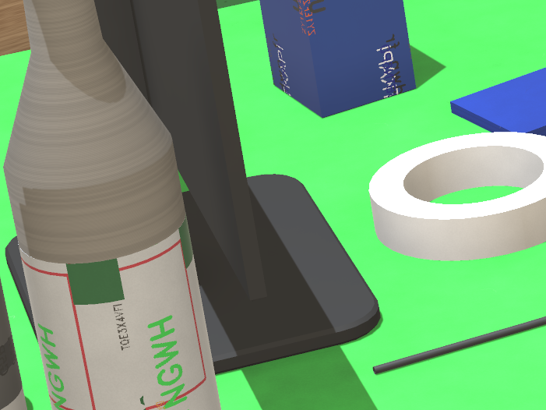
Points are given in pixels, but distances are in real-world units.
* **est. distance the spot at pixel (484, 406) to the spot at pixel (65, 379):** 0.23 metres.
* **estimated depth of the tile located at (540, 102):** 1.97 metres.
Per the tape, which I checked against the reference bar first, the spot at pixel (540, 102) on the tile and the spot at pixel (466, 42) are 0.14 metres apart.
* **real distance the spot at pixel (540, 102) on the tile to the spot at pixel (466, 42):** 0.14 metres.
